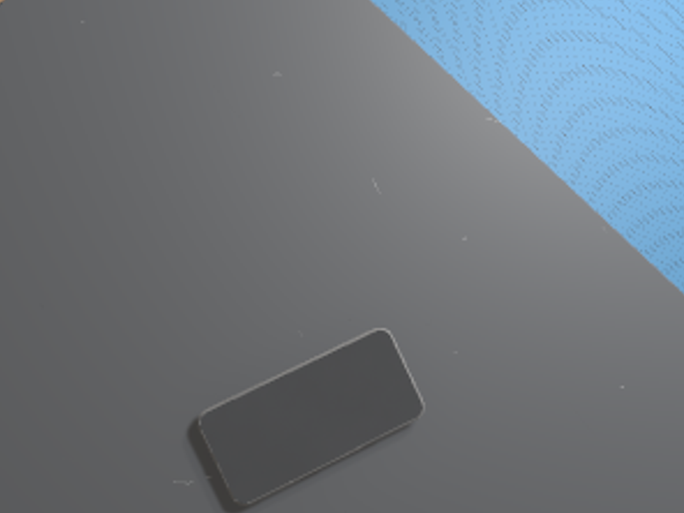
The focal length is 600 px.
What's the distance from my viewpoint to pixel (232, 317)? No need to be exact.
The camera is 44 cm from pixel (232, 317).

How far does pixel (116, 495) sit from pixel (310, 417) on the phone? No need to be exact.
They're about 15 cm apart.

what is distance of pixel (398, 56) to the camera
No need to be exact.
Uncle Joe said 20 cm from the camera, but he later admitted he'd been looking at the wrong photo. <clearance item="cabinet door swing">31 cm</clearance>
Roughly 49 cm.

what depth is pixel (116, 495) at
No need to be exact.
Roughly 41 cm from the viewpoint.

